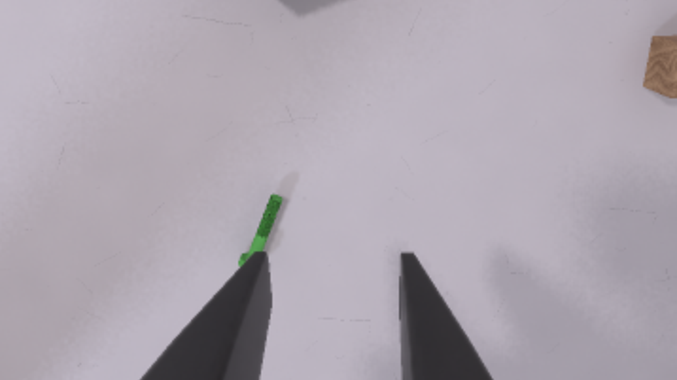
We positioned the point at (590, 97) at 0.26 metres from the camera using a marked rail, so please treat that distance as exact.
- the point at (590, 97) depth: 0.26 metres.
